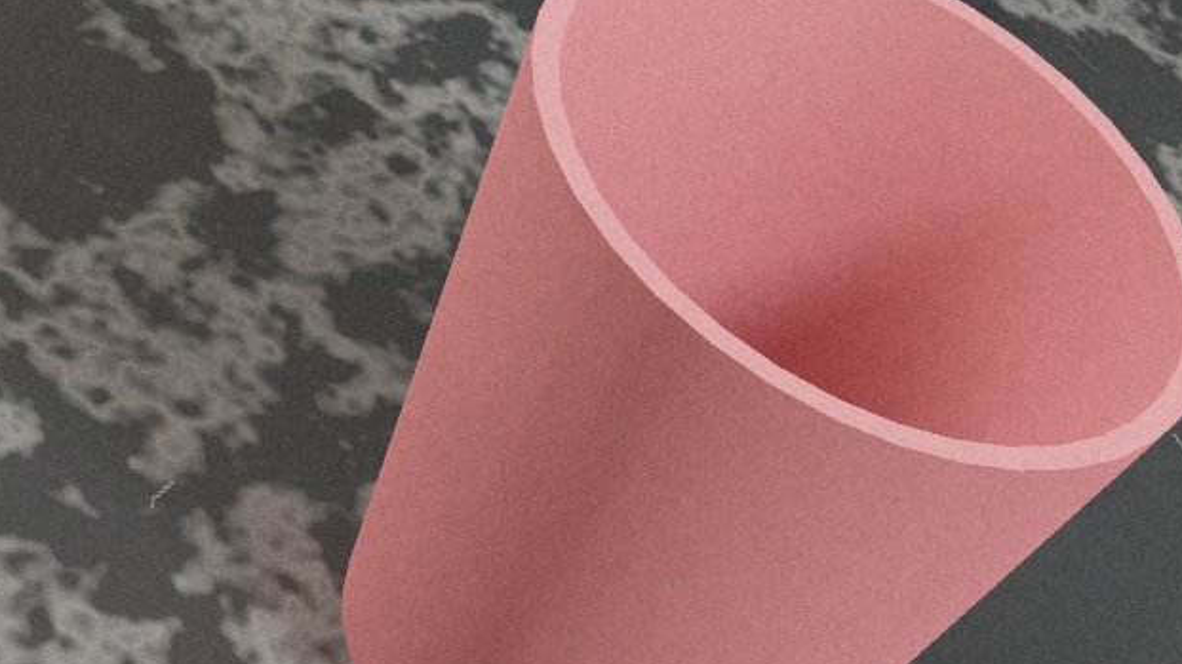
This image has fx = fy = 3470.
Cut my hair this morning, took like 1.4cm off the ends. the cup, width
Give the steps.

Depth ≈ 35.9 cm
Opposite edges: (494, 143), (937, 635)
Apparent size = sqrt((937 - 494)^2 + (635 - 143)^2) = 662 px
Real size = depth * apparent size / focal length = 35.9 * 662 / 3470 = 6.8 cm
